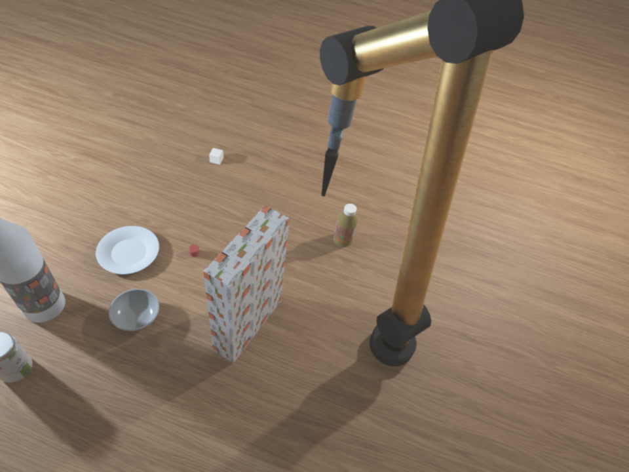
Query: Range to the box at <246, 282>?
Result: Close to 35.1 inches.
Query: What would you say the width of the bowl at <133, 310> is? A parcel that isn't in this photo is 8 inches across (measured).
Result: Around 4 inches, I'd say.
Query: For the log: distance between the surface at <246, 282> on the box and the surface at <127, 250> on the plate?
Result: 18.5 inches or so.
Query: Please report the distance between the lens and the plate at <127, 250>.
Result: Somewhere near 47.7 inches.
